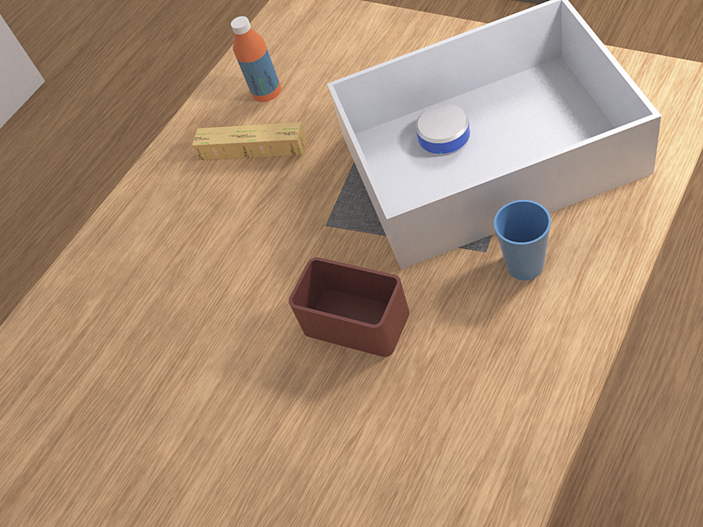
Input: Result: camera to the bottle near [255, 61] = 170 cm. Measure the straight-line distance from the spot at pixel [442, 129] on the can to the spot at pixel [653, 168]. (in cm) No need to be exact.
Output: 39 cm
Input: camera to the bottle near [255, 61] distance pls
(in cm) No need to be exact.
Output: 170 cm
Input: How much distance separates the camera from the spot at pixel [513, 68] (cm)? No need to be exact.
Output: 166 cm
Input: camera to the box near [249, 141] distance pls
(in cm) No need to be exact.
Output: 166 cm
